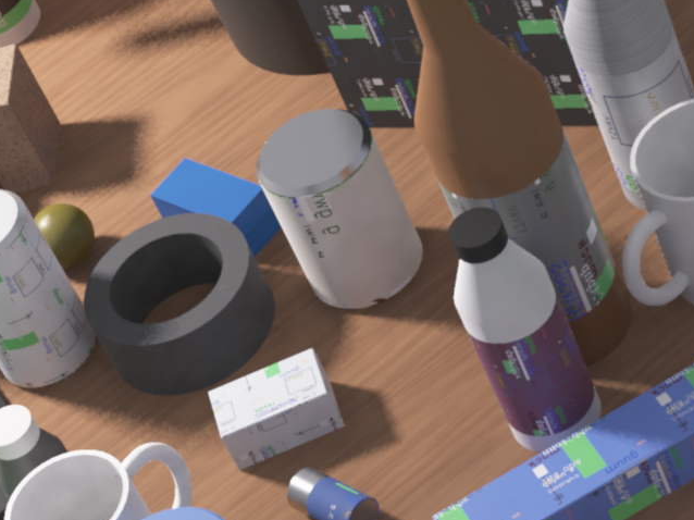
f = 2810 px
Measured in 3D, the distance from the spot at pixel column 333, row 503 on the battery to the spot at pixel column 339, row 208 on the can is 0.6 feet.
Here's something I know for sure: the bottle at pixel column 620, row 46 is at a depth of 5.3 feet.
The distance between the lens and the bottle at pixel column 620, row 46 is 5.3 feet.
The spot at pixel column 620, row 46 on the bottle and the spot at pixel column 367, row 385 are 0.8 feet apart.
